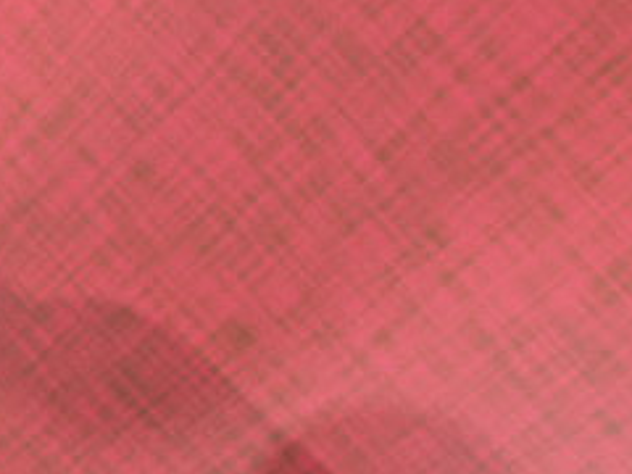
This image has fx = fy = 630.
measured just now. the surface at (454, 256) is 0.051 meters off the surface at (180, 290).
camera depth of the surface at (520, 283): 0.124 meters.
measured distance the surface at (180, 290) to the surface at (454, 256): 0.051 meters.
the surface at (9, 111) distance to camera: 0.115 meters.
